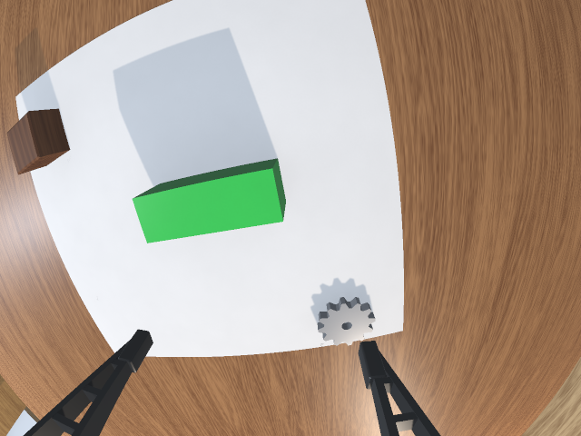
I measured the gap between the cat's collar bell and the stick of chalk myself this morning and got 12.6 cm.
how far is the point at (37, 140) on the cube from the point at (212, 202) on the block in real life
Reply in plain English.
A string stretched from the point at (212, 202) on the block to the point at (37, 140) on the cube would measure 13.6 cm.
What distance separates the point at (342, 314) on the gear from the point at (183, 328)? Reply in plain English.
The vector from the point at (342, 314) on the gear to the point at (183, 328) has a length of 12.9 cm.
